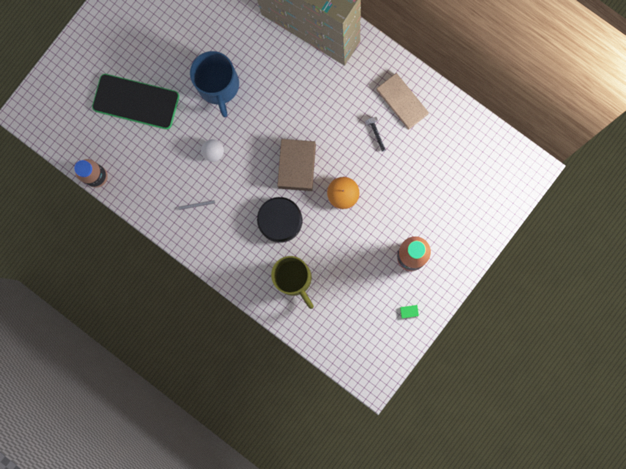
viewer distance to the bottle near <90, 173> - 6.5 feet
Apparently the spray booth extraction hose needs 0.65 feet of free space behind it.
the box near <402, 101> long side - 0.3 feet
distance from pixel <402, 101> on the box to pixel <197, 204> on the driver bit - 1.4 feet
